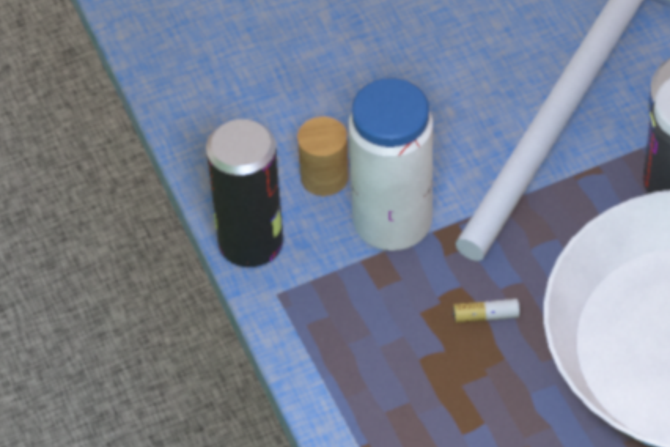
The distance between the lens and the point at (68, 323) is 278 centimetres.
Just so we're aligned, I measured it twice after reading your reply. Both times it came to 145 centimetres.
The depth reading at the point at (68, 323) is 145 centimetres.
